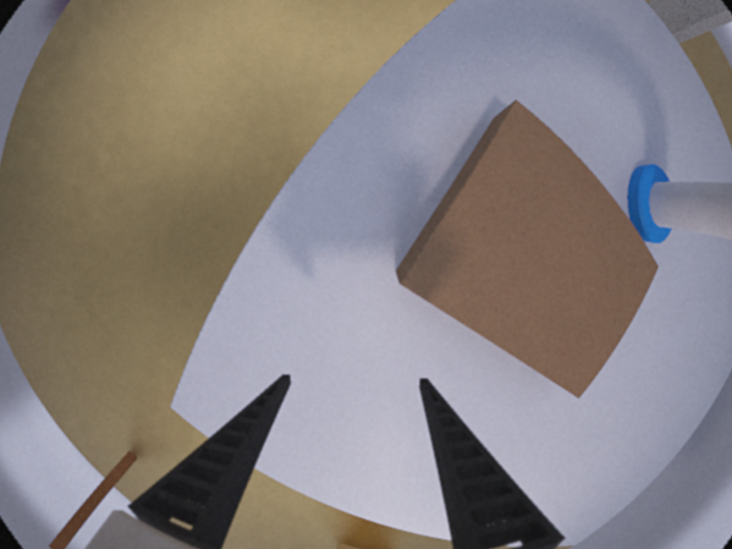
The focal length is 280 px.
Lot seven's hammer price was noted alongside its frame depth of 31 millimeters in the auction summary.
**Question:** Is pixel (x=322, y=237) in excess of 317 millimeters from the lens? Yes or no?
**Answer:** No

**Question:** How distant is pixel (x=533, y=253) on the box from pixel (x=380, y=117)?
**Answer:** 155 millimeters

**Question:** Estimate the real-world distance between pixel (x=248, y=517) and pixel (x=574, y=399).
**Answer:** 2388 millimeters

